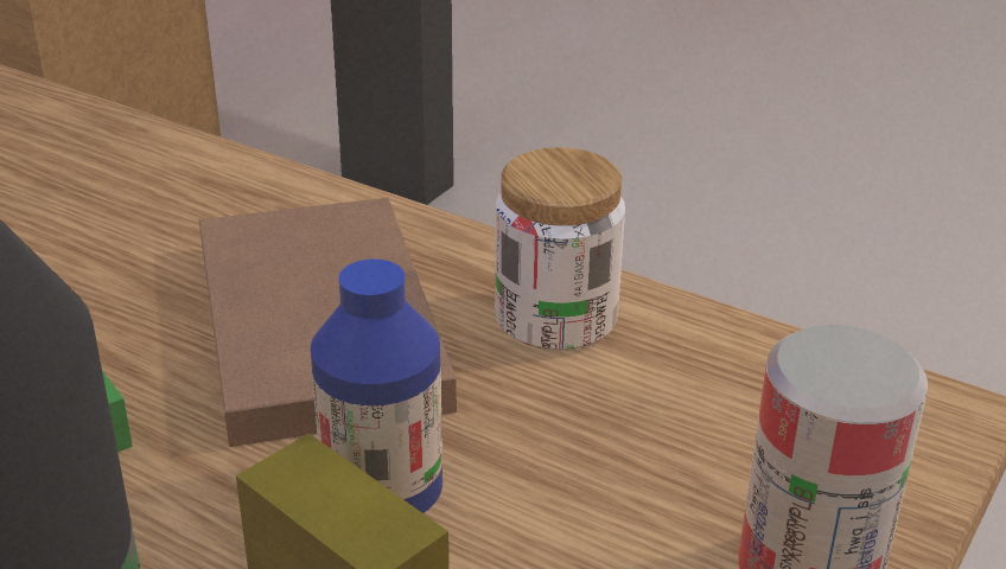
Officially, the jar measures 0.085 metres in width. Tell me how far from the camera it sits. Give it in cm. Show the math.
Actual size ≈ 8.5 cm (from the question)
Edge pixels: (496, 247), (622, 250)
Size in pixels = √((622 − 496)² + (250 − 247)²) = 126 px
Focal length ≈ 1350 px
Distance from the camera = focal length × actual size ÷ size in pixels = 1350 × 8.5 ÷ 126 = 91.1 cm
